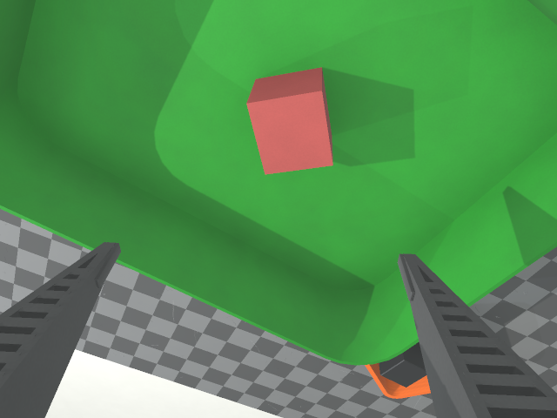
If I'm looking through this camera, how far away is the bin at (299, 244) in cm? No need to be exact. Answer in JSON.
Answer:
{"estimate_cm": 32}
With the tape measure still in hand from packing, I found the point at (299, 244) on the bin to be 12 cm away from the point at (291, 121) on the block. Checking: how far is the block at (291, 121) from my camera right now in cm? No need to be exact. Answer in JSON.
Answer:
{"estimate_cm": 21}
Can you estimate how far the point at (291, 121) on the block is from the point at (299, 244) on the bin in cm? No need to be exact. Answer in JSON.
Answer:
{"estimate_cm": 12}
